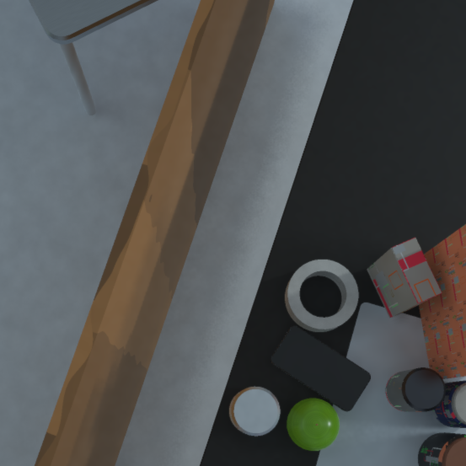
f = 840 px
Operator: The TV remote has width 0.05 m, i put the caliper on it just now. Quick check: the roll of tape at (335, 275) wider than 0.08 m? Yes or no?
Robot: yes
